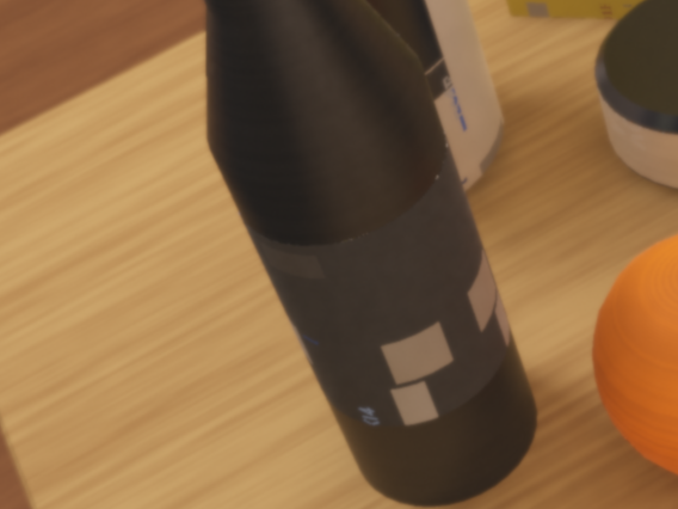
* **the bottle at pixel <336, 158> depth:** 16.2 in.
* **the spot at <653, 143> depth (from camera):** 21.8 in.
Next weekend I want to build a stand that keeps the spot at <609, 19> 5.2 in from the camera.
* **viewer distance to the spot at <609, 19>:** 25.5 in.
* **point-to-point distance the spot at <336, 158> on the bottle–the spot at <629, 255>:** 6.9 in.
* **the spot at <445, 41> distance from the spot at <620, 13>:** 4.5 in.
